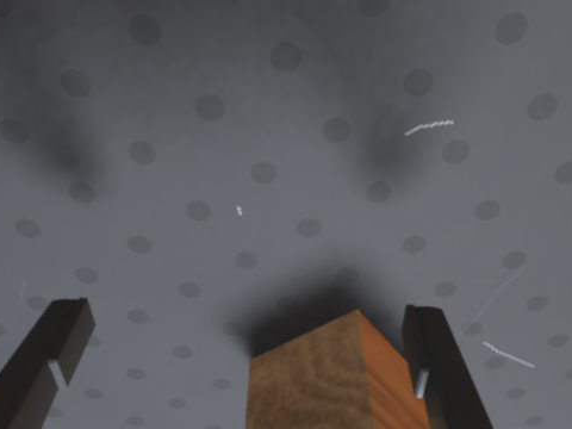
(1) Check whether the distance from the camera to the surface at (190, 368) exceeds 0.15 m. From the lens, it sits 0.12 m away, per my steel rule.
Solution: nope
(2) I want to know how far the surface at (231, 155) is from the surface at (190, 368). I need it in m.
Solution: 0.06 m
